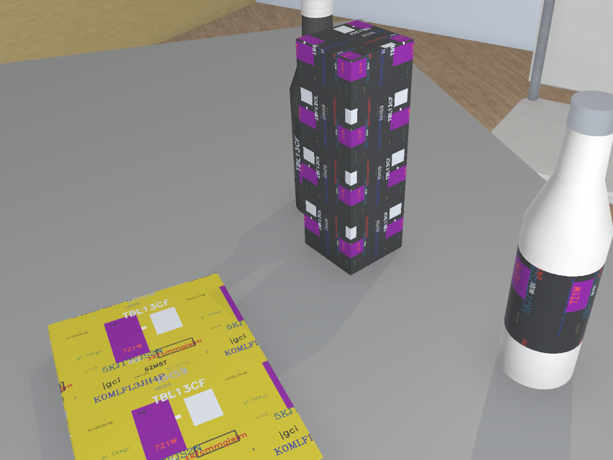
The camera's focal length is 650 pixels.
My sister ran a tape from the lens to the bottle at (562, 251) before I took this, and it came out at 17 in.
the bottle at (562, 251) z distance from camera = 17 in
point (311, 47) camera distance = 21 in
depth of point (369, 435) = 19 in
